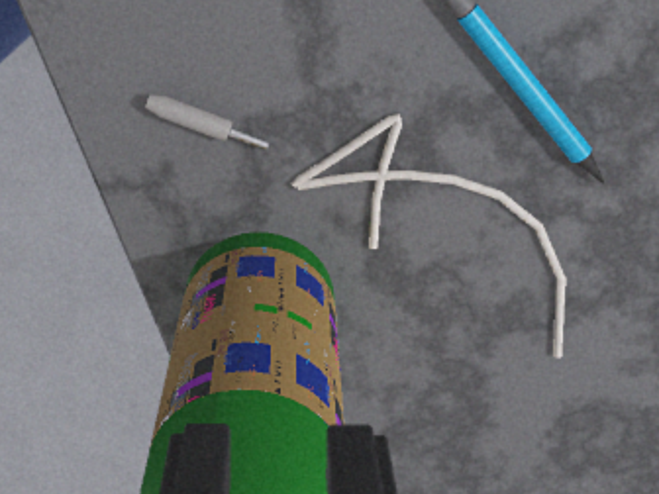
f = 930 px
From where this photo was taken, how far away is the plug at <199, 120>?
38.3 cm
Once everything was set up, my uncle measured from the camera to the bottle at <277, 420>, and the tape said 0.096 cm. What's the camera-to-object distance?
Roughly 29.8 cm. The 0.096 cm figure must have the wrong number or unit.
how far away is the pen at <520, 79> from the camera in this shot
37.9 cm
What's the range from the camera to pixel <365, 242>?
42.1 cm
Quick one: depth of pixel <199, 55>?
38 cm
